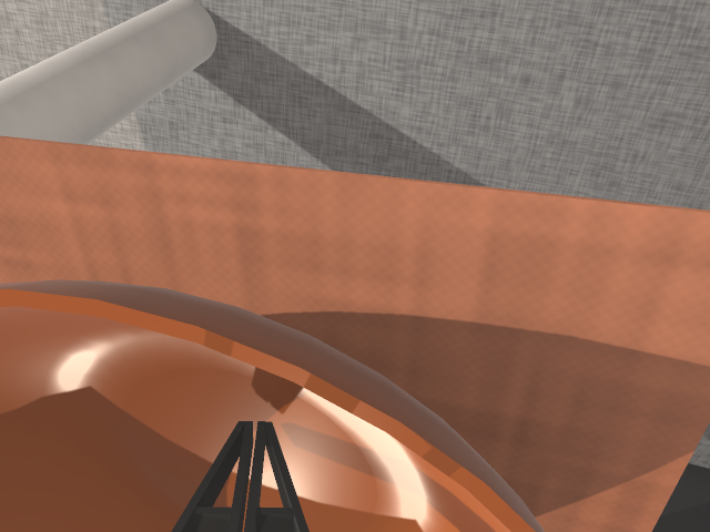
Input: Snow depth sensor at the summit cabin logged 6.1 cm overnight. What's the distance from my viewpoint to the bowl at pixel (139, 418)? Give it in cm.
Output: 14.8 cm
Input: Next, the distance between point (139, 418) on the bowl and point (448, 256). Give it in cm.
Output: 9.2 cm
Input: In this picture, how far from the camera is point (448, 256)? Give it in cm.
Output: 10.4 cm
